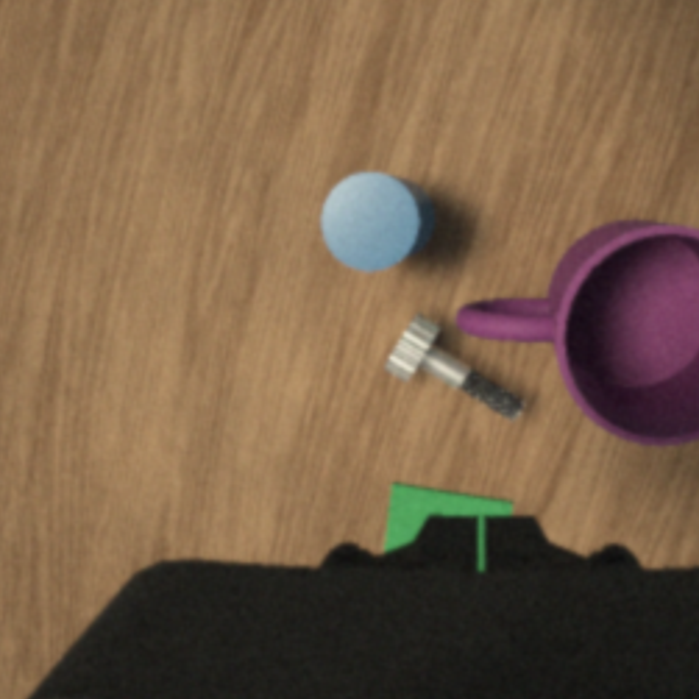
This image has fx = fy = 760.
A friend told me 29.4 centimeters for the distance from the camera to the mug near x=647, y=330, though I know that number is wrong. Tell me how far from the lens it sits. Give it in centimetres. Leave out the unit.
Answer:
31.3
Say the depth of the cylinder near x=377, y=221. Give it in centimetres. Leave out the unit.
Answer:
27.8
